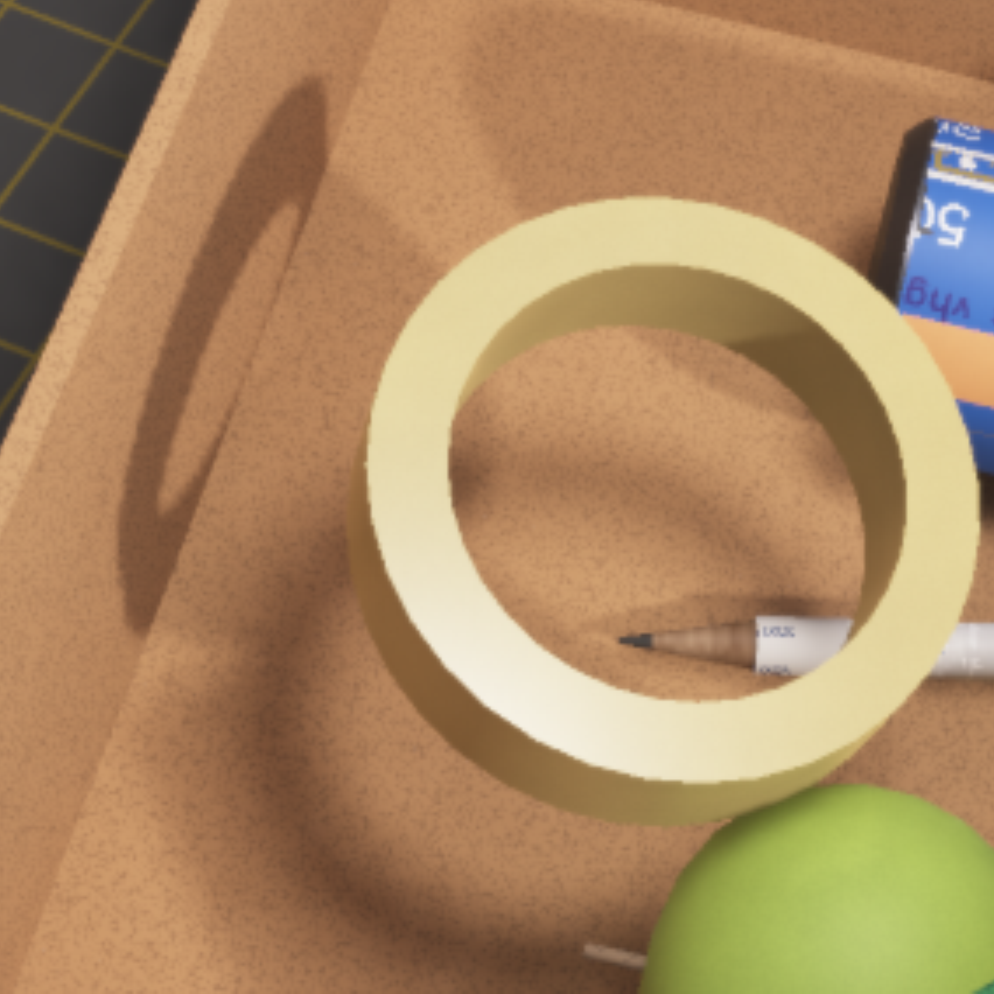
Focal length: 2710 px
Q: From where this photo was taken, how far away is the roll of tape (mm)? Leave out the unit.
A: 466
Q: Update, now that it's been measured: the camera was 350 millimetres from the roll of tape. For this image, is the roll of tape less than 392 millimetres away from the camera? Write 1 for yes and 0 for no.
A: 1
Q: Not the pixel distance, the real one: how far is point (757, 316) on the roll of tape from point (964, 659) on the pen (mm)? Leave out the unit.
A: 69
